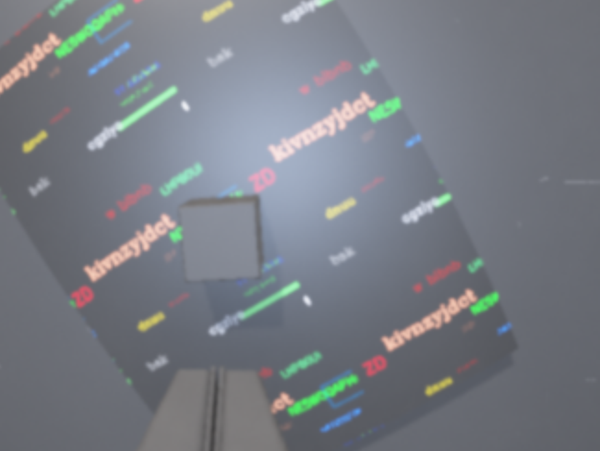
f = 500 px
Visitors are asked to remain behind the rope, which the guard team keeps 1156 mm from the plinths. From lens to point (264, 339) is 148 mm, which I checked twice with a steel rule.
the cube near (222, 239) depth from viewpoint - 123 mm
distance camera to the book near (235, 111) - 137 mm
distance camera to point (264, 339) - 148 mm
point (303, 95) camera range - 137 mm
